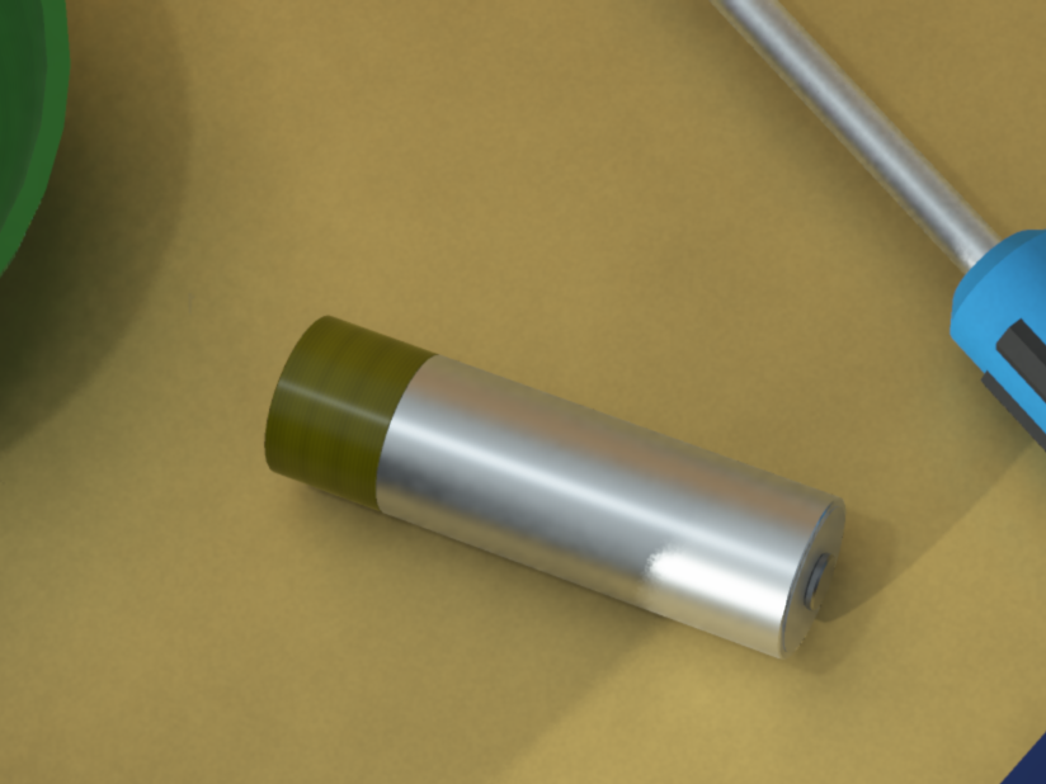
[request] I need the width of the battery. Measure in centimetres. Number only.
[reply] 2.1
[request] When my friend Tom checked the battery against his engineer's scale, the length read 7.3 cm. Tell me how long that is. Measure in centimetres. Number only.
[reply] 7.3
